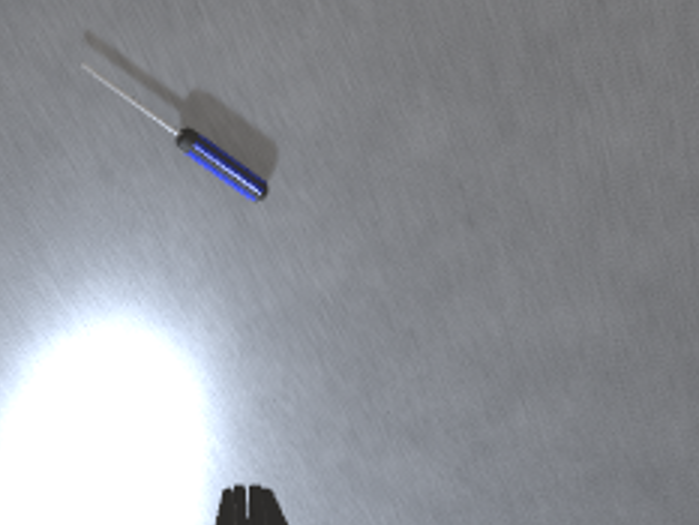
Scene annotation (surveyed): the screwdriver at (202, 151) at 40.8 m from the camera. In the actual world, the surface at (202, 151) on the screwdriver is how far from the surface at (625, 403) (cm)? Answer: 36.5cm
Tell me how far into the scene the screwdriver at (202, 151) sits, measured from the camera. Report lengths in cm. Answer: 40.8 m can't be right. It looks like about 40.8cm.
